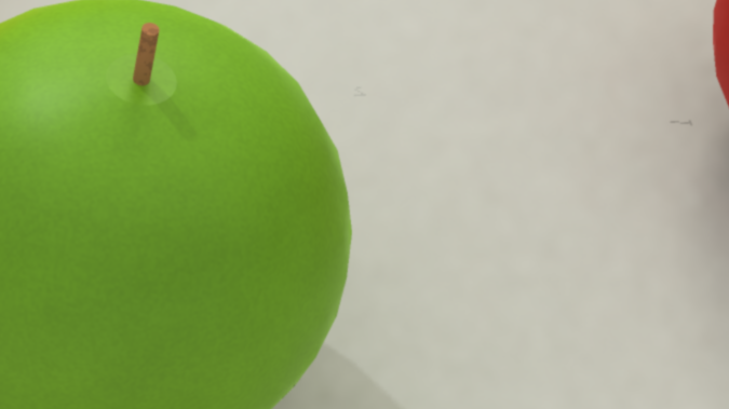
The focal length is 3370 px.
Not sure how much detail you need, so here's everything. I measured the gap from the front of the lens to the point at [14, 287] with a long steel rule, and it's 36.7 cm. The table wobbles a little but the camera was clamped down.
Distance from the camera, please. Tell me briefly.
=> The answer is 36.7 cm.
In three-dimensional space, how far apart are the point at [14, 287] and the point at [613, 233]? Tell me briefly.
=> 10.4 cm
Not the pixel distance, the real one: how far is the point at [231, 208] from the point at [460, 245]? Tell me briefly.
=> 7.2 cm
